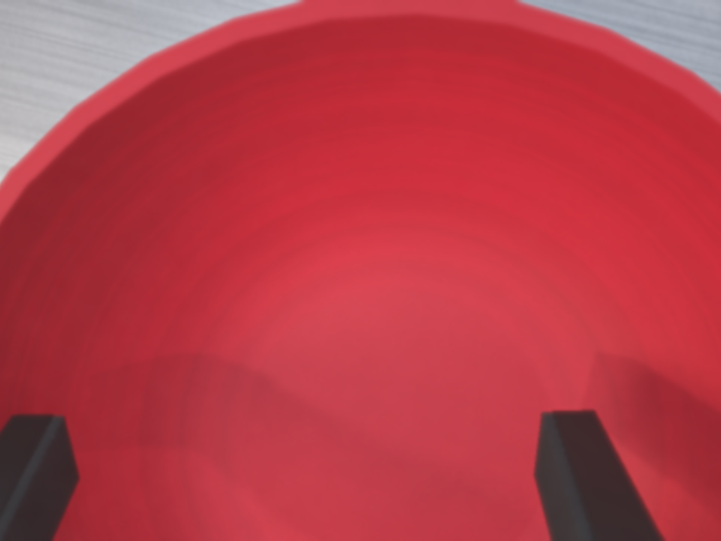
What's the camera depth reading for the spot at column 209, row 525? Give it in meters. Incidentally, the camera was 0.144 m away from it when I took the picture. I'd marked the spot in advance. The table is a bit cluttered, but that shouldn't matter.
0.144
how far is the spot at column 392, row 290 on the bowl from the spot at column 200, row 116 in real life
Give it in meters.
0.047
